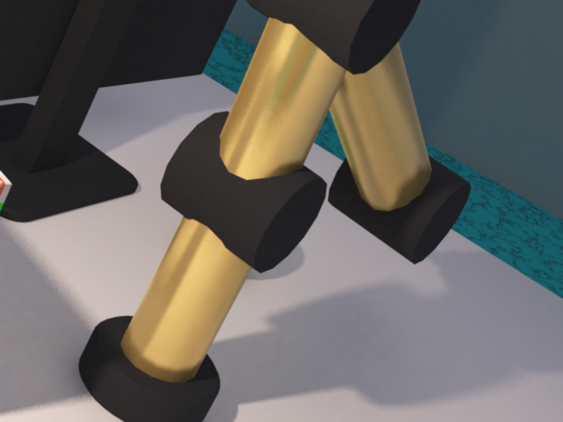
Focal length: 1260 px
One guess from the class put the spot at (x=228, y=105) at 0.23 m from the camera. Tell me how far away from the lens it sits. around 1.687 m
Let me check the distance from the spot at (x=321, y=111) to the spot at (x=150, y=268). around 0.371 m
